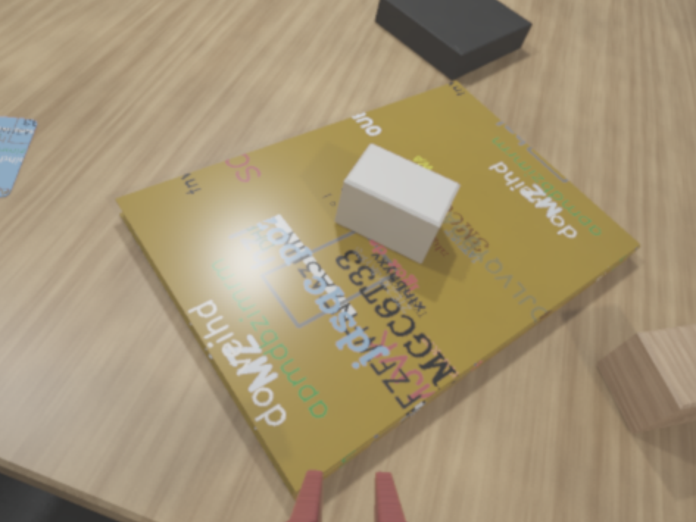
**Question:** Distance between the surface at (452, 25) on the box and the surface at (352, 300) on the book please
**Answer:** 237 millimeters

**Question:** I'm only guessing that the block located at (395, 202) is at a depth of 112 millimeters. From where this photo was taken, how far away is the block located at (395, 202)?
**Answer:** 231 millimeters

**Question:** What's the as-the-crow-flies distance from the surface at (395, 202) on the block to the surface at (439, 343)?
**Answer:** 65 millimeters

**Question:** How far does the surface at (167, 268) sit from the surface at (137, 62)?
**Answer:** 162 millimeters

